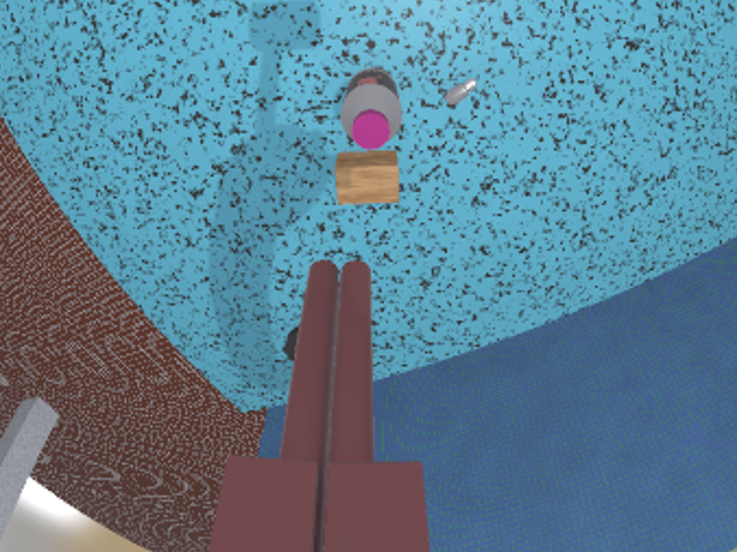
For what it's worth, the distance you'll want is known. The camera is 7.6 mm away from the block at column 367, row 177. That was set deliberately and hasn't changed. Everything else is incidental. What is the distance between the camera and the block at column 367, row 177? Roughly 443 mm. The 7.6 mm figure must have the wrong number or unit.
